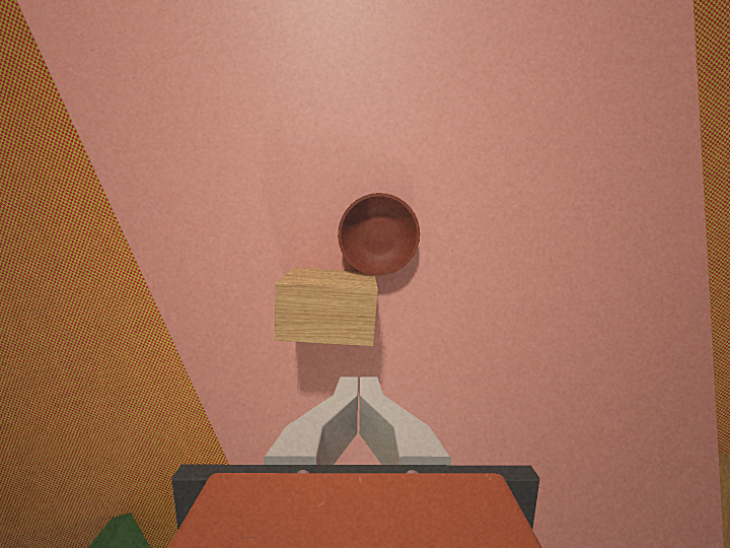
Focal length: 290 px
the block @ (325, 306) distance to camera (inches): 9.4
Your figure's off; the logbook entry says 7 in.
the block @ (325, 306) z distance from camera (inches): 7
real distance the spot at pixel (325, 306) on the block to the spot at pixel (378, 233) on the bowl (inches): 2.8
